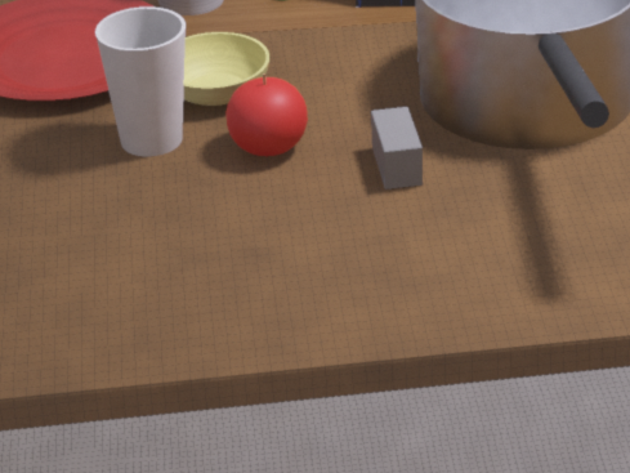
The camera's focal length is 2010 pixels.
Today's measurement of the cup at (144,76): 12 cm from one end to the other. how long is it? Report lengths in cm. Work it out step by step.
Physical size = 12.0 cm (given)
Answer: 12.0 cm
